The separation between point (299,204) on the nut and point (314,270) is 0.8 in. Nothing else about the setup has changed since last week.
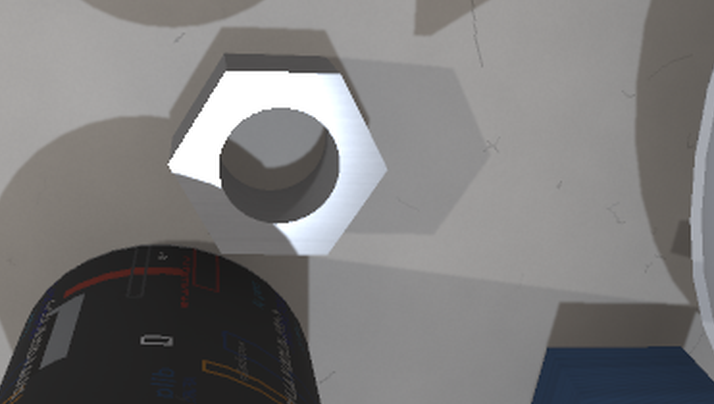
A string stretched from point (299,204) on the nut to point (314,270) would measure 0.8 in.
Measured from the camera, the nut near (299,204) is 5.3 in away.
